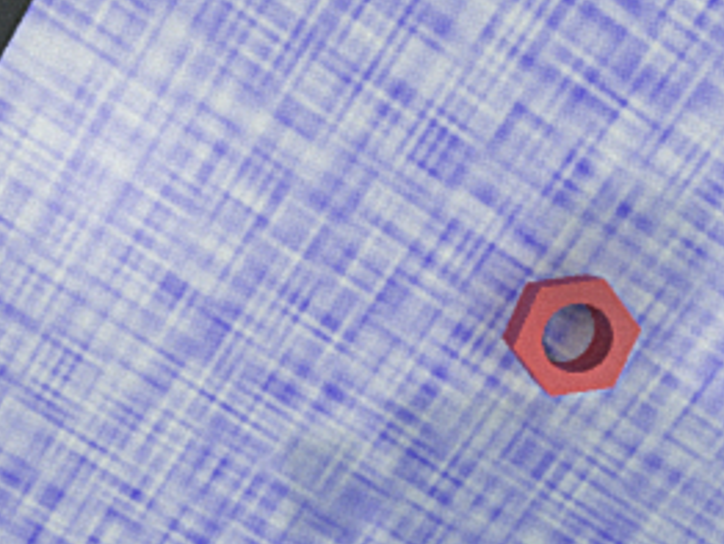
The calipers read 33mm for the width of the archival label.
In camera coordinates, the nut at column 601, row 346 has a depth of 243mm.
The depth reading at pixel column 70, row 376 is 245mm.
